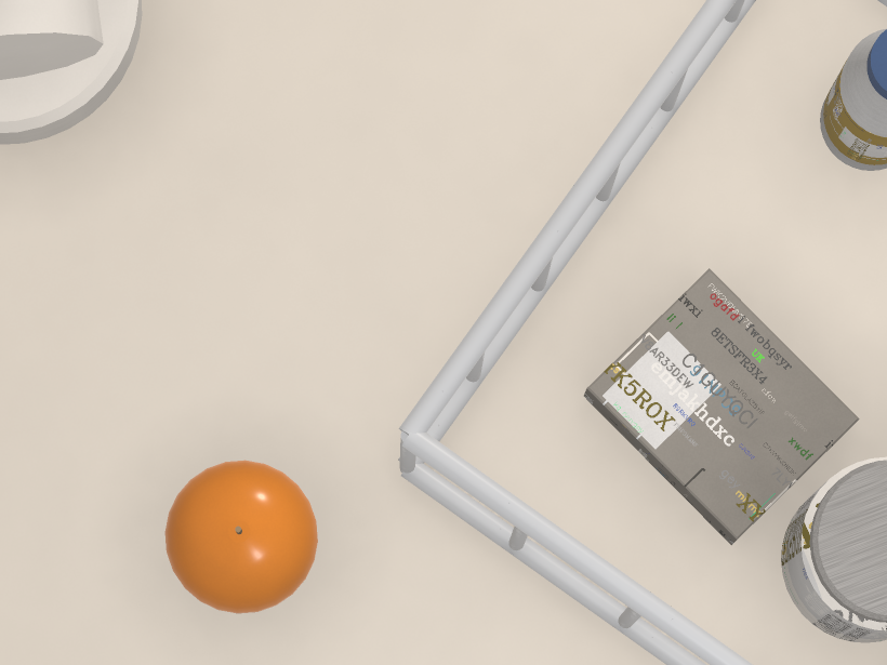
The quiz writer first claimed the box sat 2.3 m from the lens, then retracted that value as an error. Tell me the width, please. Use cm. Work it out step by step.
Distance ~ 175.2 cm
Opposite edges: (645, 331), (795, 481)
Size in the image = sqrt((795 - 645)**2 + (481 - 331)**2) = 212 px
Focal length ~ 4290 px
Real size = distance * size in the image / focal length = 175.2 * 212 / 4290 = 8.7 cm
